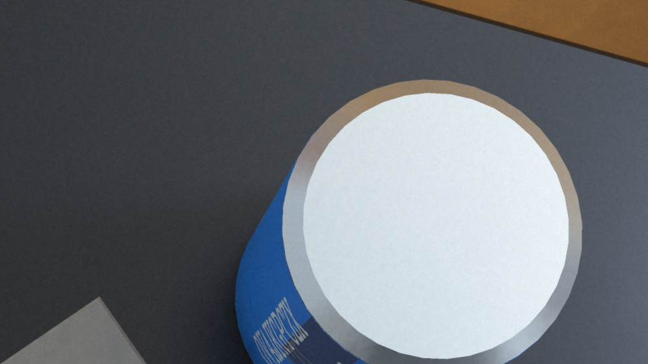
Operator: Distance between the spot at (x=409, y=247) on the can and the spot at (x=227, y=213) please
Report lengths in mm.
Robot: approx 129 millimetres
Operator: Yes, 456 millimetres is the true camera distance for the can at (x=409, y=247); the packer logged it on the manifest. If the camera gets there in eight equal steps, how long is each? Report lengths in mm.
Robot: That would be 57 millimetres.
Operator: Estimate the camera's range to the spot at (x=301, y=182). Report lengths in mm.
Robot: 457 millimetres from the camera.
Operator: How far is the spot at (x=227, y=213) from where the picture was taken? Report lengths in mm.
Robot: Depth: 577 millimetres.
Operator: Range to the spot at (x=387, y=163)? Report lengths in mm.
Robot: The depth is 459 millimetres.
